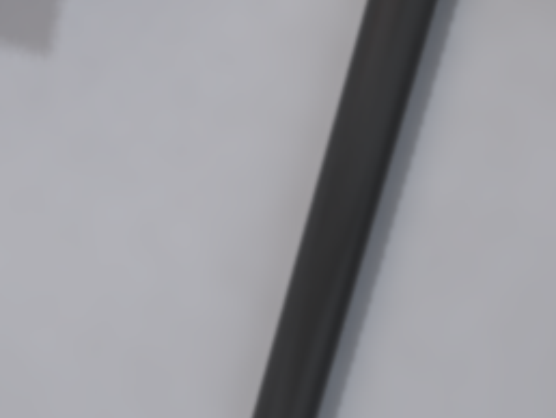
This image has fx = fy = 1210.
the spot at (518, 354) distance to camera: 6.3 in
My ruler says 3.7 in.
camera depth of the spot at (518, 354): 3.7 in
